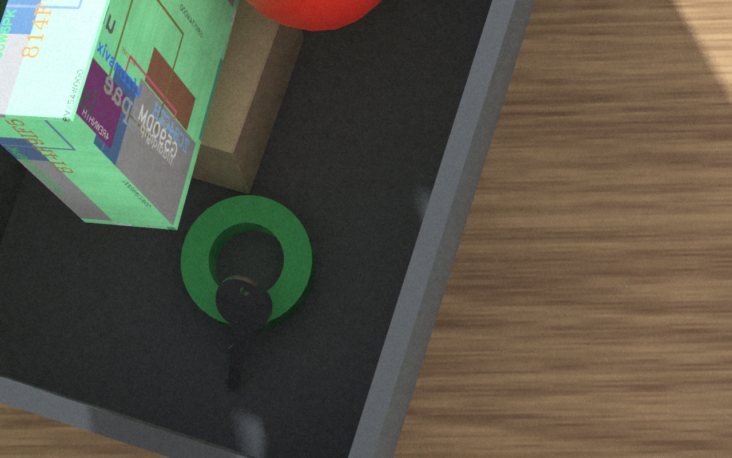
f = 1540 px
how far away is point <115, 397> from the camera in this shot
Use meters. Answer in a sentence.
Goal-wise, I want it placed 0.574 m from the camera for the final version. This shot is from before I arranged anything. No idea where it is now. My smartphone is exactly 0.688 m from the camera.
Point <115, 397> sits about 0.66 m away.
